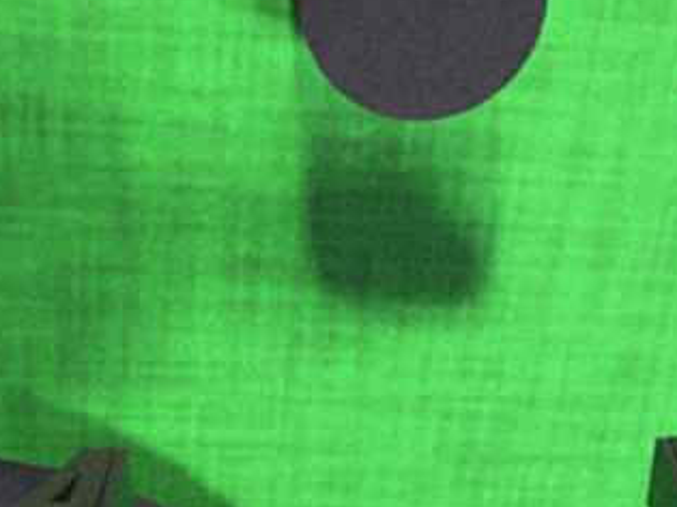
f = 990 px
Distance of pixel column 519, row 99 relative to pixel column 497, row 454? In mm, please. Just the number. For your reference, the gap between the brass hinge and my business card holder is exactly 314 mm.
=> 73
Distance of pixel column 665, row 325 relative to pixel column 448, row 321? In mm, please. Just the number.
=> 42
